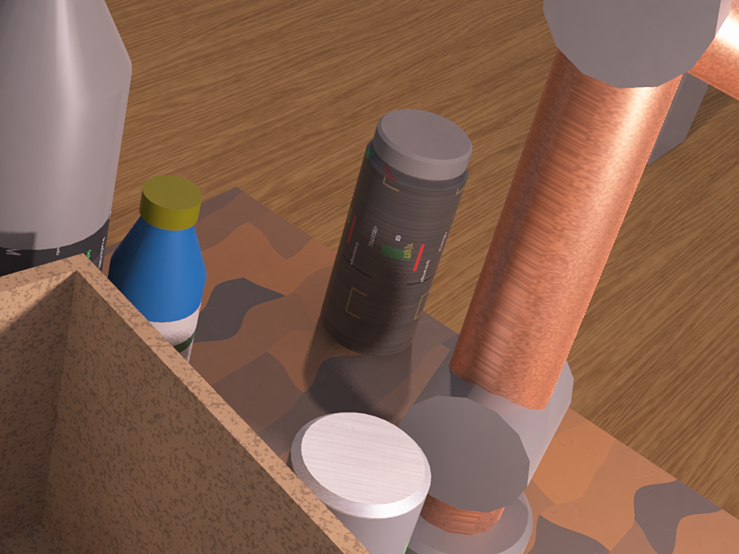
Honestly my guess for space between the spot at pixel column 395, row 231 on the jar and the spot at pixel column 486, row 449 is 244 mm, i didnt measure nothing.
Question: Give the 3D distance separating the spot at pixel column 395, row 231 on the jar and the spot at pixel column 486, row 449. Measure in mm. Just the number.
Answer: 187

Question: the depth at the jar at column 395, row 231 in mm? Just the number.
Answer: 798

